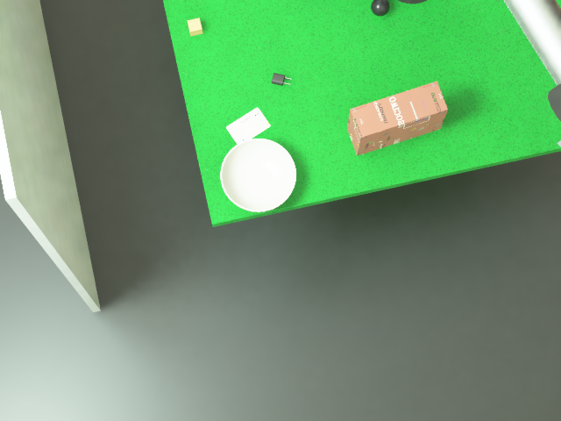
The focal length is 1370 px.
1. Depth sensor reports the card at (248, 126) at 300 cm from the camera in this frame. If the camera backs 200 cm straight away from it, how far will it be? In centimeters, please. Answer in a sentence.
That would be 500 cm.
